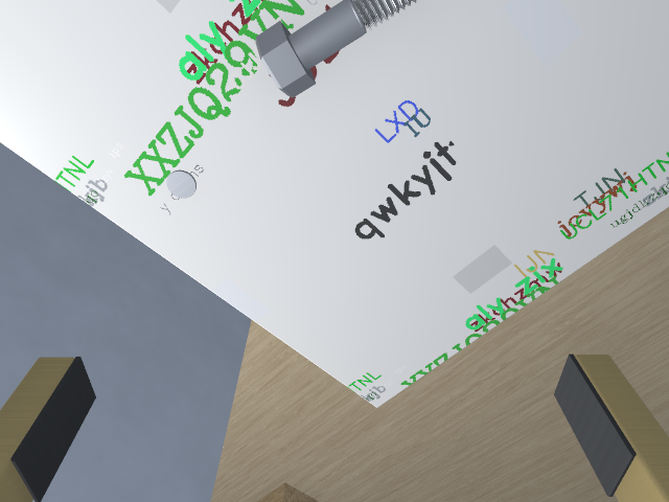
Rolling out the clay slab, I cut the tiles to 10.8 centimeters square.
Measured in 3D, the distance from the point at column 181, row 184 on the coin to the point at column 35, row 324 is 35.5 centimeters.
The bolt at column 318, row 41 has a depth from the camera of 23.5 centimeters.
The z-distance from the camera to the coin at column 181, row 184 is 29.8 centimeters.
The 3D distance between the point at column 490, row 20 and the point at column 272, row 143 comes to 14.2 centimeters.
